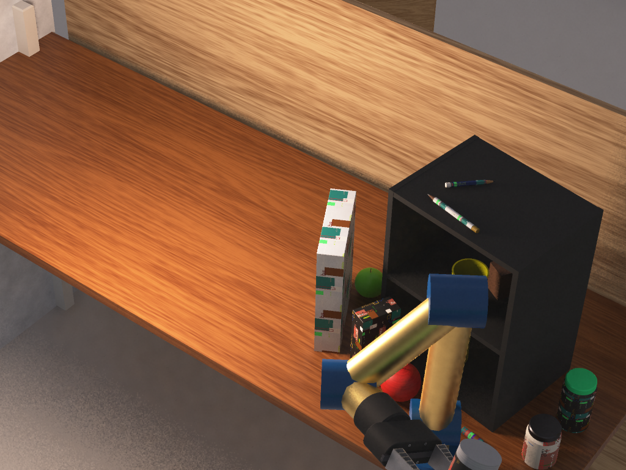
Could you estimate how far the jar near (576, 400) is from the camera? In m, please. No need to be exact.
Roughly 2.6 meters

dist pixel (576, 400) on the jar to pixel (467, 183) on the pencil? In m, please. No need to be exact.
Roughly 0.5 meters

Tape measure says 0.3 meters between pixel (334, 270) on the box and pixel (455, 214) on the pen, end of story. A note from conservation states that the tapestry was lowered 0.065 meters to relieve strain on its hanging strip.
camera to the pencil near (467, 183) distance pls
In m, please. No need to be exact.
Roughly 2.5 meters

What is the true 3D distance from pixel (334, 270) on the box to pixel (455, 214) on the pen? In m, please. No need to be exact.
0.3 meters

